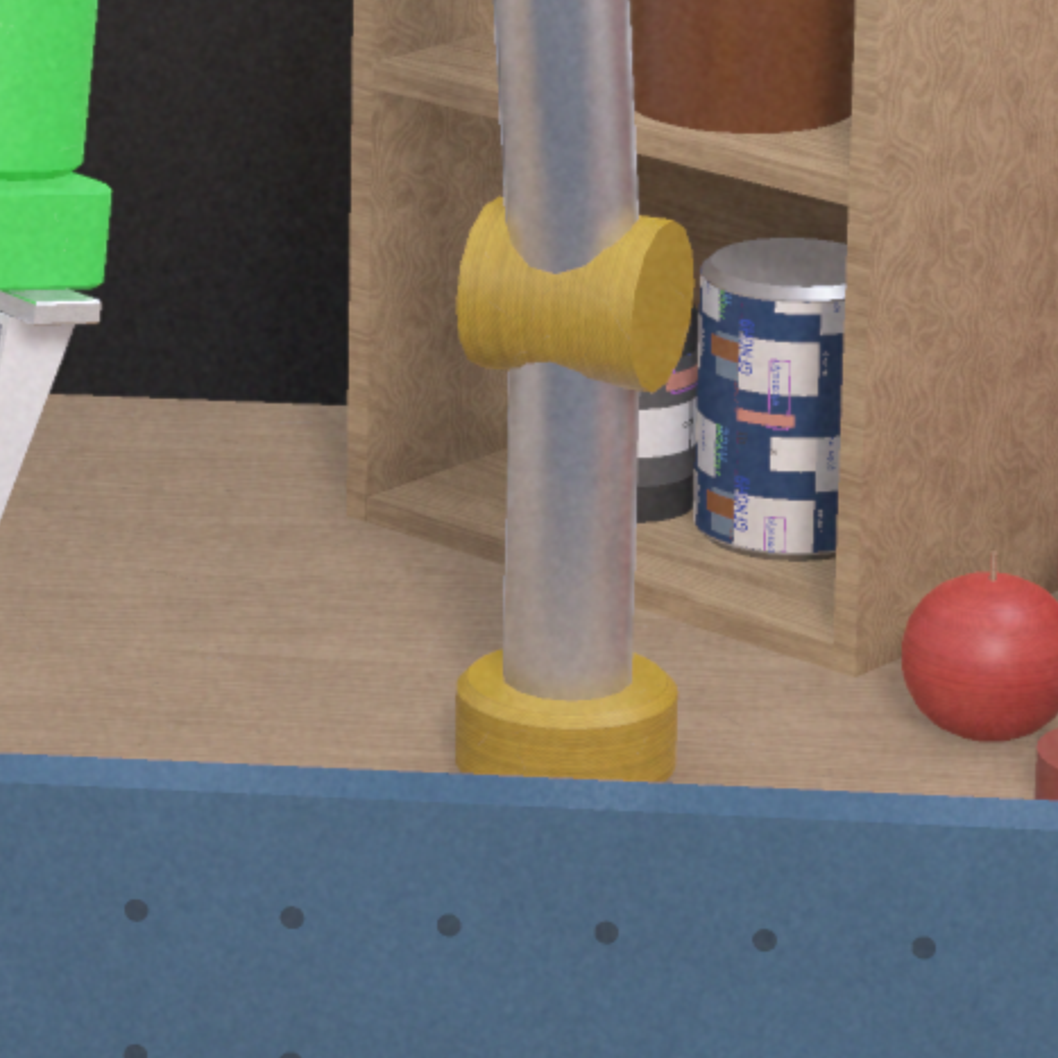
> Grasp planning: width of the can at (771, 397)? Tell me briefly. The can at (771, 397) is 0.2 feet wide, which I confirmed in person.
From what you told me, 0.2 feet.
